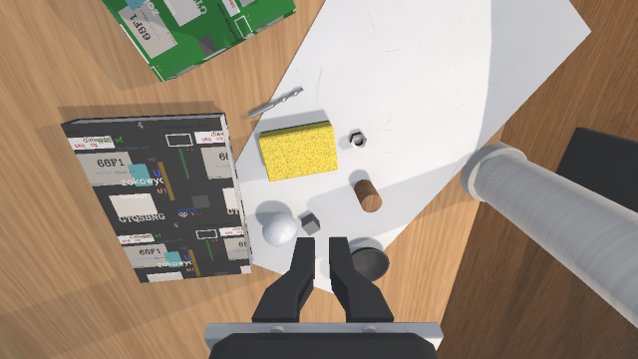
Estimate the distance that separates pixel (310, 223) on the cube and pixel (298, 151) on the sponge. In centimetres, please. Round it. 12 cm
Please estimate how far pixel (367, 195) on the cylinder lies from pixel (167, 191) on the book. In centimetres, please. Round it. 26 cm
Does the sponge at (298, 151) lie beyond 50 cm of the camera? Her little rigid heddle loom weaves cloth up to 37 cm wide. nope
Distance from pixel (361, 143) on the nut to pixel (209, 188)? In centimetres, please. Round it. 21 cm
